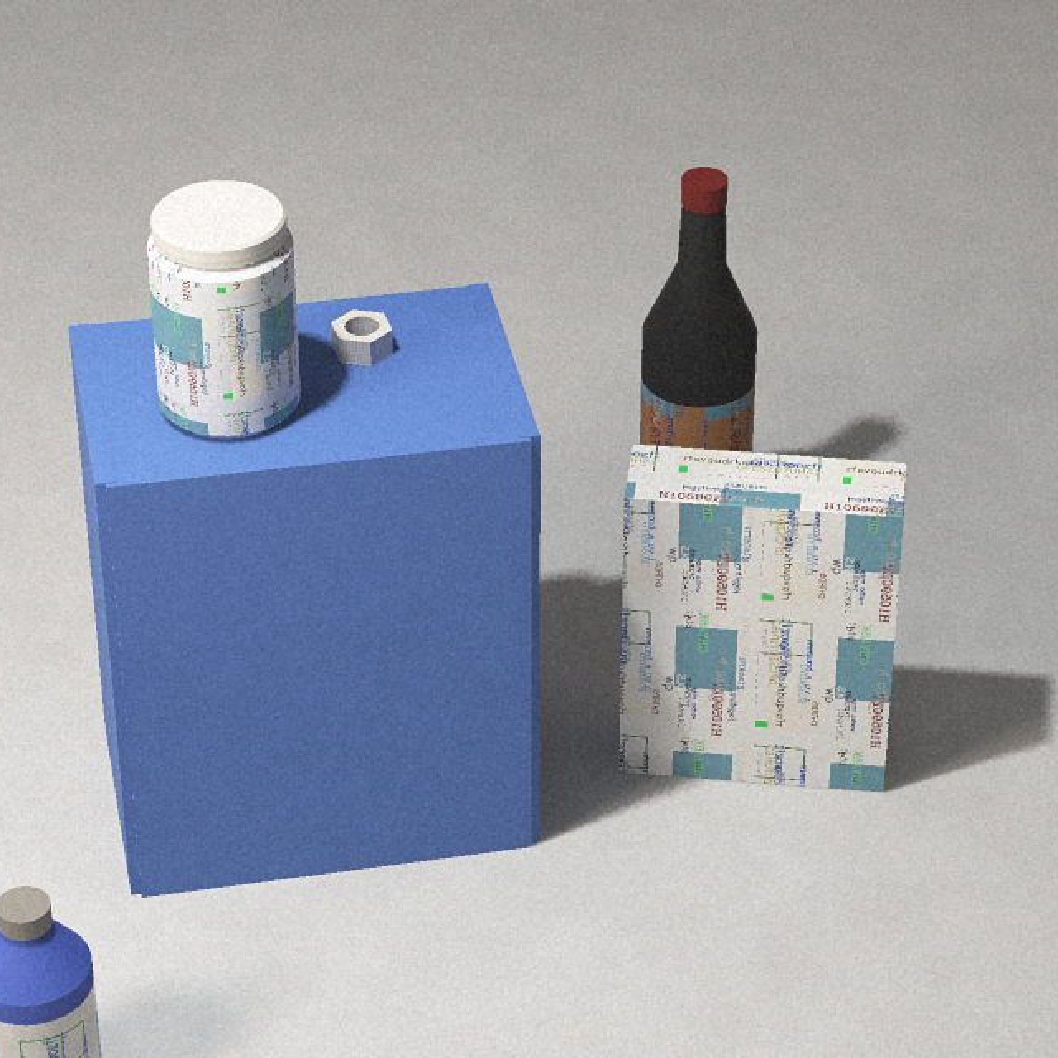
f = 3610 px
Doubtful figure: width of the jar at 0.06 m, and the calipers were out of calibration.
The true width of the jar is 0.08 m.
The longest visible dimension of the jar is 0.14 m.
